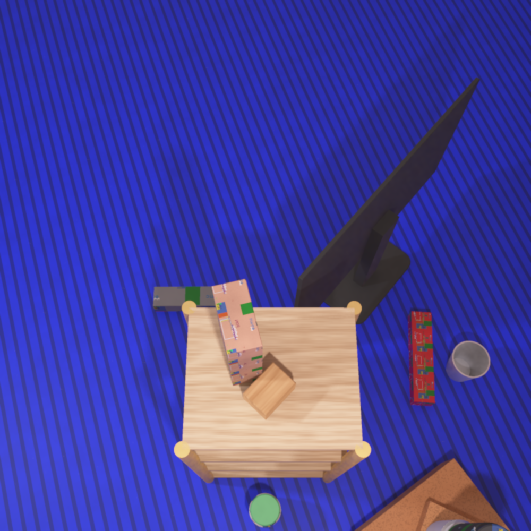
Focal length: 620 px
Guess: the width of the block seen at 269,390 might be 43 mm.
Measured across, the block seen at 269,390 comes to 44 mm.
